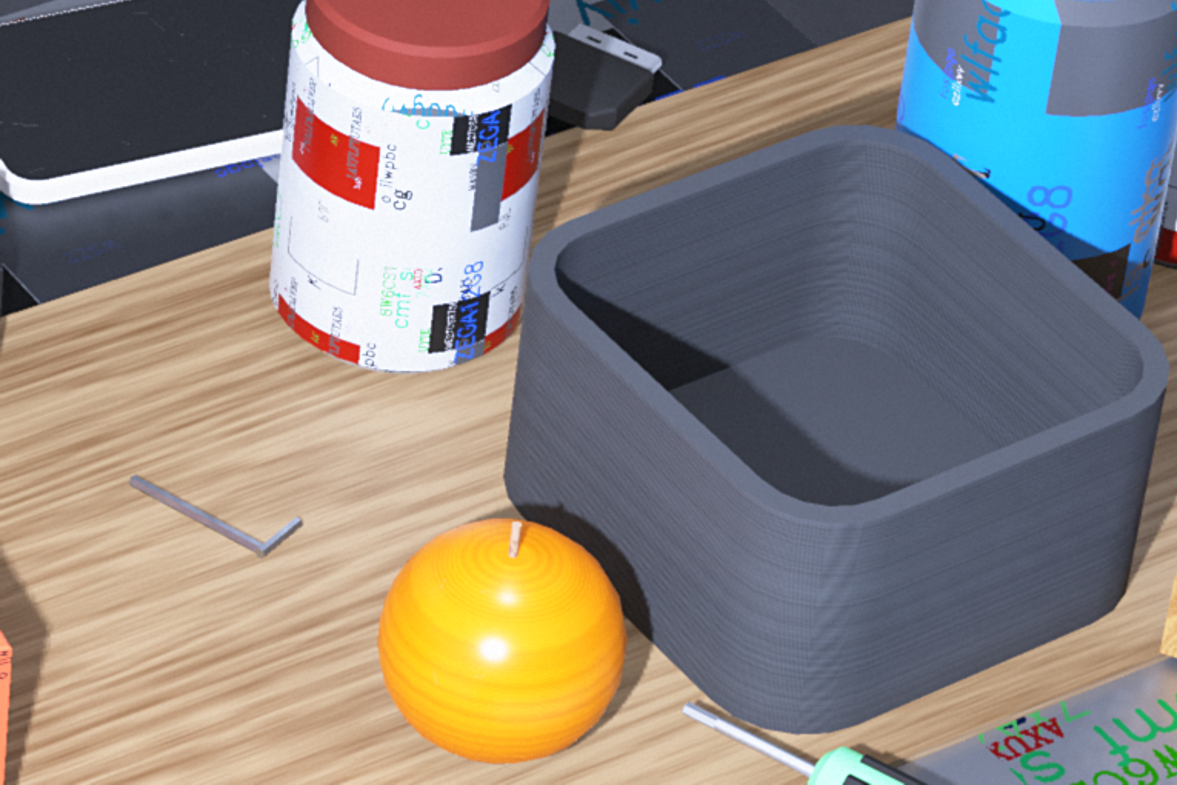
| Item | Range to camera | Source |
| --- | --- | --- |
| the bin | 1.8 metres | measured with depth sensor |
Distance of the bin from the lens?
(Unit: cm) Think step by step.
Depth ≈ 180.0 cm (your figure)
There's nothing to calculate: the depth is 180.0 cm.
